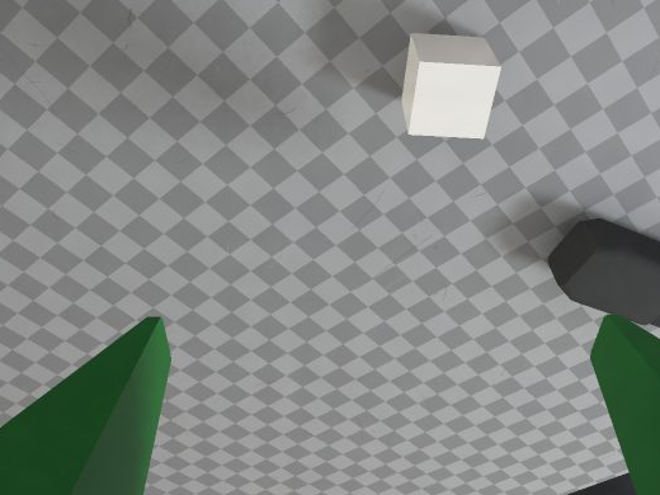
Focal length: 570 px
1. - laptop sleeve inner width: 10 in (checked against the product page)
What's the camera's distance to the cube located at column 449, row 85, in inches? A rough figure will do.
5 in
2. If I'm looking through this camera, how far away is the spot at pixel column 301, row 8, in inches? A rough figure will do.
5 in
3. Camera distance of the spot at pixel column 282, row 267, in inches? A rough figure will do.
8 in
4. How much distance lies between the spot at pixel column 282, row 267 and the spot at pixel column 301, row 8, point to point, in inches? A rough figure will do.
3 in
